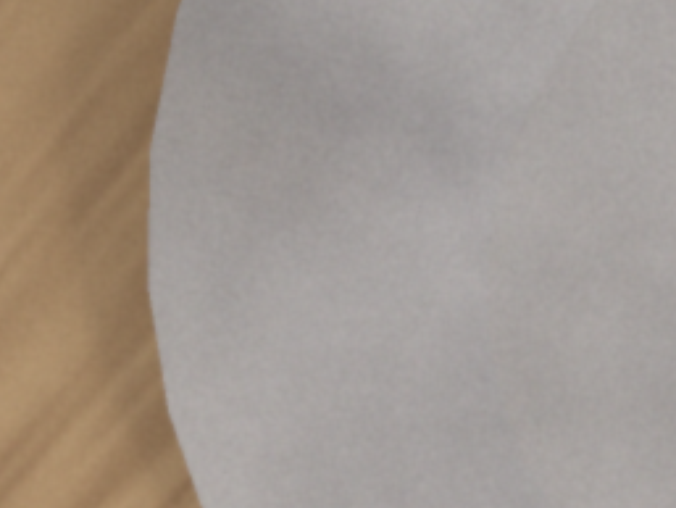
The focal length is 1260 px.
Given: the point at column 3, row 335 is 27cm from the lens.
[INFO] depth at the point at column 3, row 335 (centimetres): 27
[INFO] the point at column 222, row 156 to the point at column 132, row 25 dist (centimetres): 3.4
